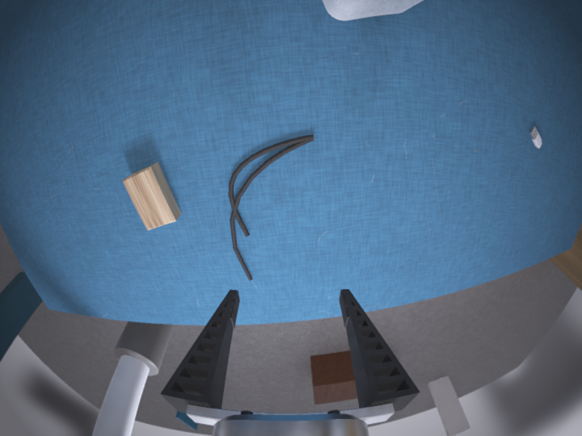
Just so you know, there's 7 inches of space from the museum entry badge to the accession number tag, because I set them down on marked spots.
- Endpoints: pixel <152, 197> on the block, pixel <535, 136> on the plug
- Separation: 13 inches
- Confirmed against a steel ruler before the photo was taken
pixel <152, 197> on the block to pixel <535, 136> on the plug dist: 13 inches
